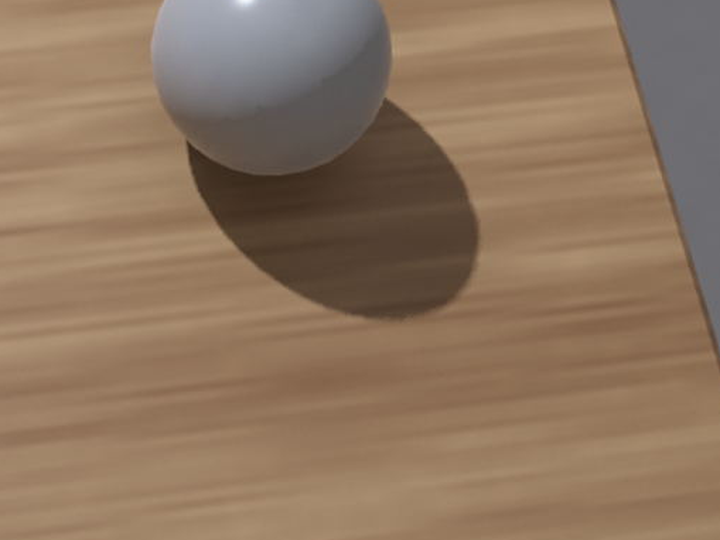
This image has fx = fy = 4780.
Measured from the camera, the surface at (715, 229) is 65 inches away.
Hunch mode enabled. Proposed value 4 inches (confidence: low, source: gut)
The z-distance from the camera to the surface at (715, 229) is 65 inches.
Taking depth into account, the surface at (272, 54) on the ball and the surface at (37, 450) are 3 inches apart.
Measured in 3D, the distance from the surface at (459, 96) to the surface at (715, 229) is 31 inches.
